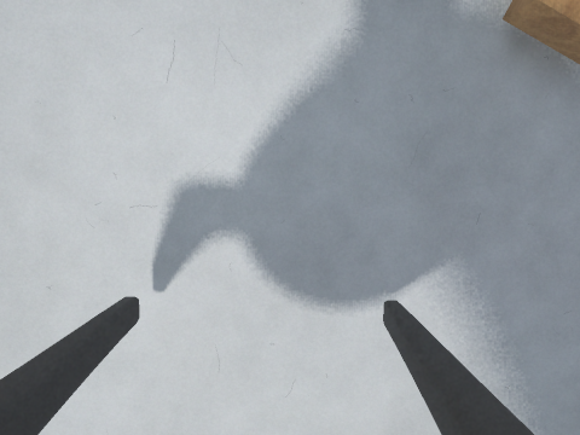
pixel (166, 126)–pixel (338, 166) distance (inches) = 2.7
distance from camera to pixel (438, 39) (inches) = 6.1
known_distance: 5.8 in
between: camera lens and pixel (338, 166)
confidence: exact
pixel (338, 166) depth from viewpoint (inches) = 5.8
